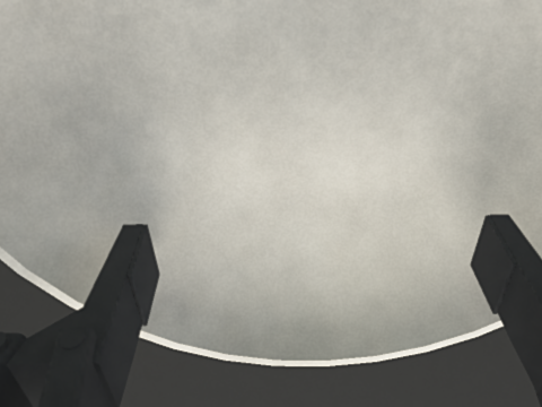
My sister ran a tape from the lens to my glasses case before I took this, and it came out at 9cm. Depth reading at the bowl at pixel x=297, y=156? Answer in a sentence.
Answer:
The distance between the lens and the bowl at pixel x=297, y=156 is 14.7cm.
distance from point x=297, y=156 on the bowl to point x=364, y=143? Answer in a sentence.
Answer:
The distance from point x=297, y=156 on the bowl to point x=364, y=143 is 2.1cm.
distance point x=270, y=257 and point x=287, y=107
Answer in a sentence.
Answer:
From point x=270, y=257 to point x=287, y=107 it is 4.9cm.
